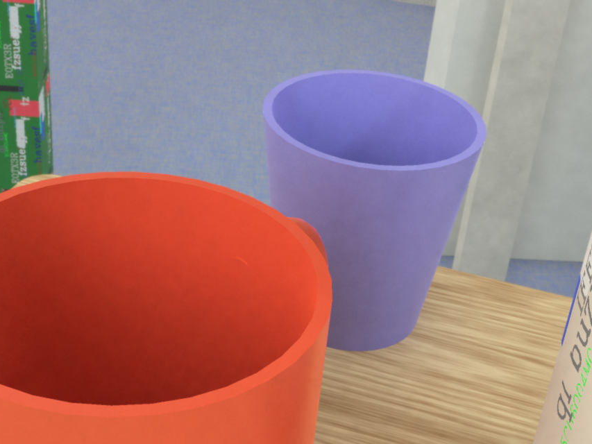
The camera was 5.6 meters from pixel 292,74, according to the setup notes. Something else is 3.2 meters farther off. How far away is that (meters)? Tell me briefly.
Going by the figure you gave, it's 8.8 meters.
